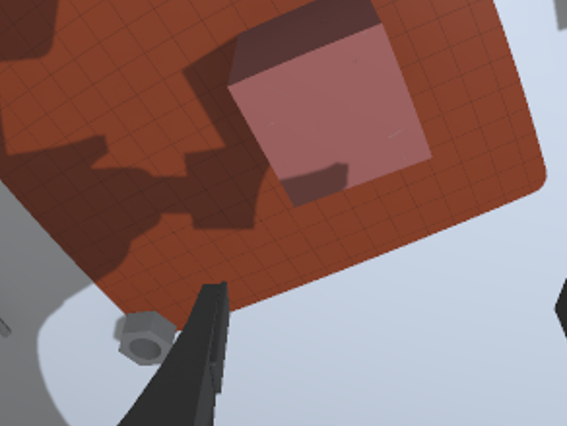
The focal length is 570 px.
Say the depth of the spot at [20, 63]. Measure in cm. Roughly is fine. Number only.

25

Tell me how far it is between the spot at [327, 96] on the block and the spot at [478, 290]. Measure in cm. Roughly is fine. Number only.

19

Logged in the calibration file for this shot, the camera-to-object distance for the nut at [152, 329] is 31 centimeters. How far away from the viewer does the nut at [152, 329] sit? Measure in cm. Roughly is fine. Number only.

31

